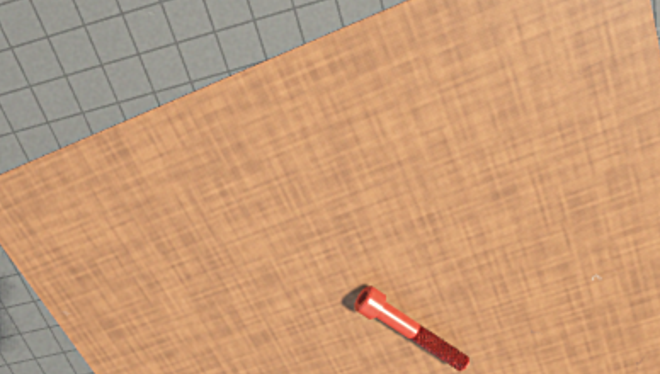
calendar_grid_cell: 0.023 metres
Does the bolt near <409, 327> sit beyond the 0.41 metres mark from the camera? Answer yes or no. no
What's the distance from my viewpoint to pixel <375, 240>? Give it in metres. Somewhere near 0.294 metres.
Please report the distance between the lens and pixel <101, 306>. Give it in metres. Depth: 0.31 metres.
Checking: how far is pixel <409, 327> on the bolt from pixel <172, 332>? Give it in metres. Somewhere around 0.104 metres.
